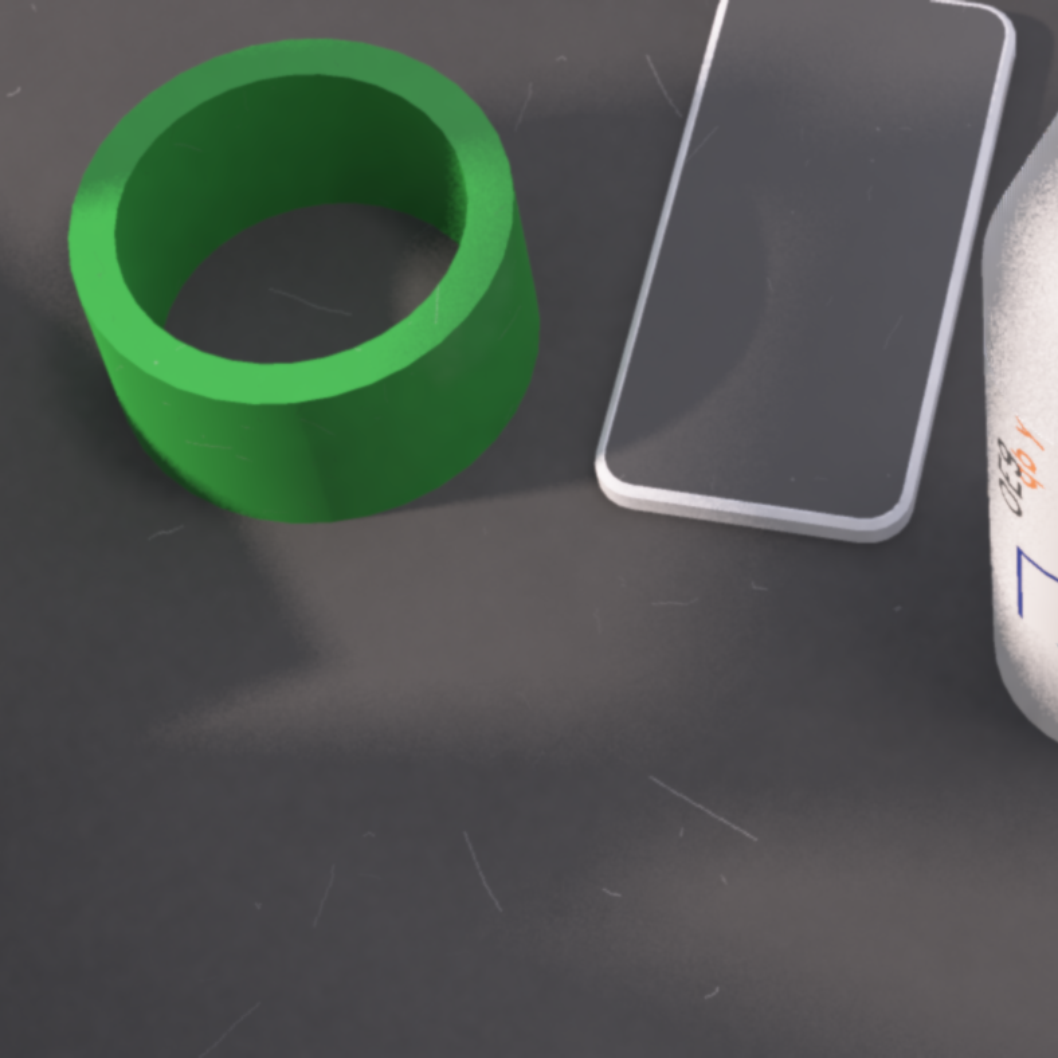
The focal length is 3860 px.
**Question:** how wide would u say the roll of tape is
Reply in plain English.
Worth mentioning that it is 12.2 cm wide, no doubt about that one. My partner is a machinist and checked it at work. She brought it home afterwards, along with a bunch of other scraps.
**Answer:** The physical width of the roll of tape comes out to 12.2 cm.

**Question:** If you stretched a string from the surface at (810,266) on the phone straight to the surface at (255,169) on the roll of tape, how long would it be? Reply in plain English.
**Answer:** Measured in 3D, the distance from the surface at (810,266) on the phone to the surface at (255,169) on the roll of tape is 16.8 cm.

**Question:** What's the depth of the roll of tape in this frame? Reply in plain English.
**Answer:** Along the camera's viewing axis, the roll of tape is 115 cm out.

